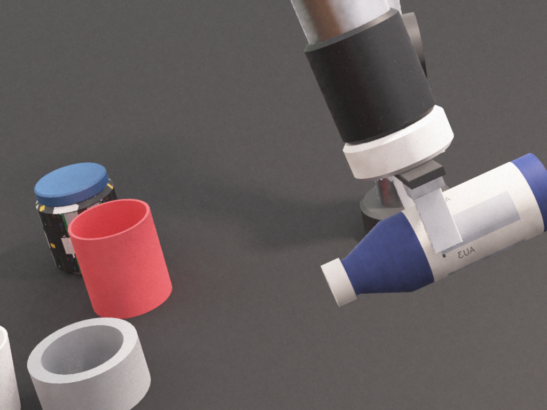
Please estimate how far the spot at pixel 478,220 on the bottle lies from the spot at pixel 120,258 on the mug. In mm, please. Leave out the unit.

473

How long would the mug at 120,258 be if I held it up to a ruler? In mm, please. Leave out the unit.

125

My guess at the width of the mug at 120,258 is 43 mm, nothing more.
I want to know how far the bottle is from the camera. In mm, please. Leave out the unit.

721

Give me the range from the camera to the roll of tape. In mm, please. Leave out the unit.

1044

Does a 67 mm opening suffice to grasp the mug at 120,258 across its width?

nope

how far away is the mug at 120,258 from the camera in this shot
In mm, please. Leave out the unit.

1098

